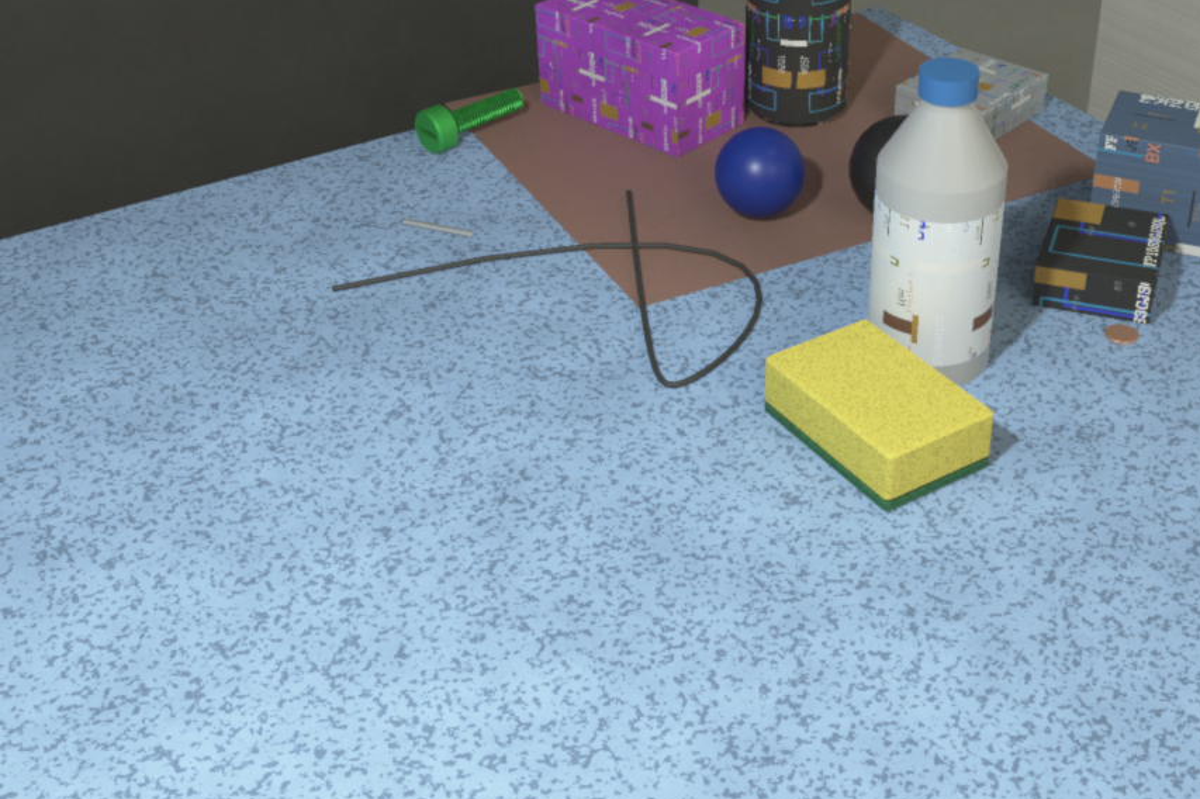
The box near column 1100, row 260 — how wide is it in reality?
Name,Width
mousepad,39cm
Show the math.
Depth ≈ 96.1 cm
Endpoints: (1041, 250), (1158, 269)
Size in pixels = √((1158 − 1041)² + (269 − 250)²) = 119 px
Focal length ≈ 1680 px
True size = depth × size in pixels / focal length = 96.1 × 119 / 1680 = 6.8 cm
